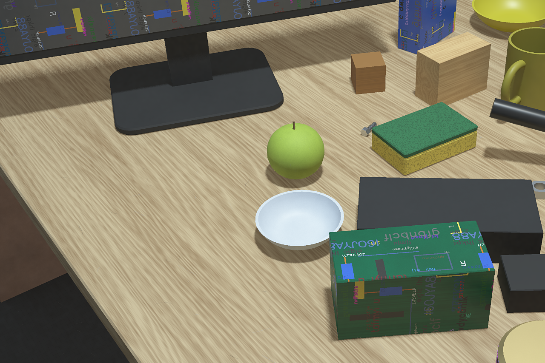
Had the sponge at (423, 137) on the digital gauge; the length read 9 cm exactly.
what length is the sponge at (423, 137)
9 cm
